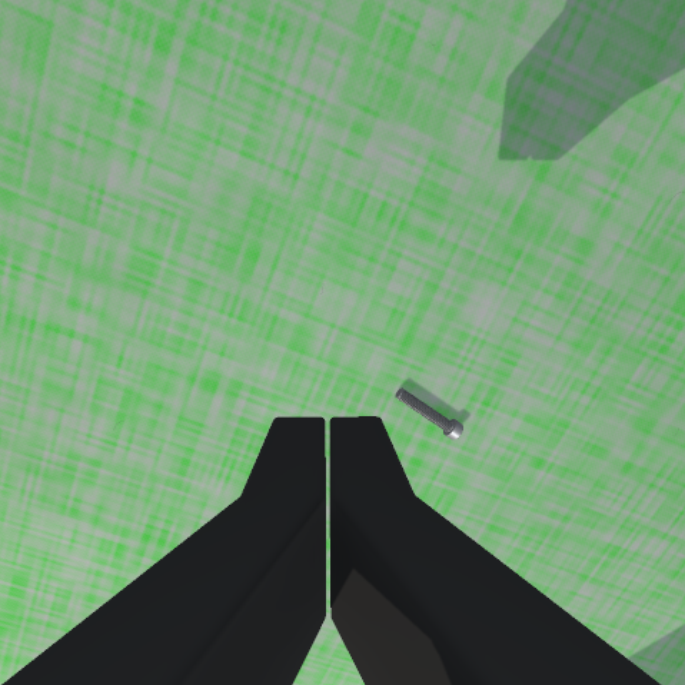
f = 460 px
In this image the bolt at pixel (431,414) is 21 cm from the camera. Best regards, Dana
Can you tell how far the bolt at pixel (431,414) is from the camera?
21 cm.
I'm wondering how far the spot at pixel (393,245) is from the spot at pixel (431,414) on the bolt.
7.8 cm.
